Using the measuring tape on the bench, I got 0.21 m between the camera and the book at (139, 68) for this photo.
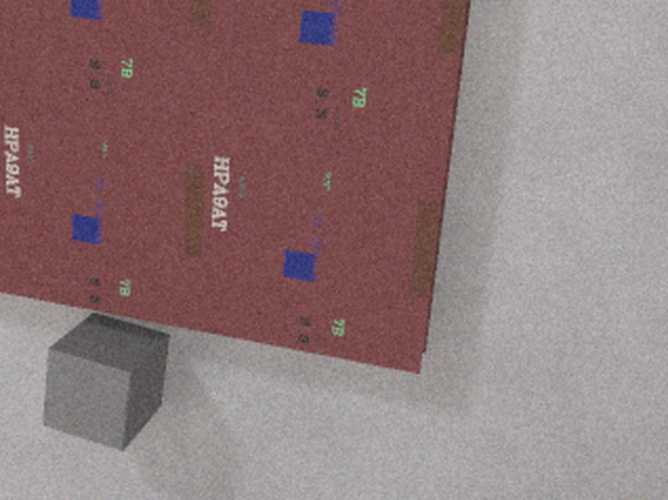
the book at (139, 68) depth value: 0.21 m
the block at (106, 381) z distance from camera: 0.23 m
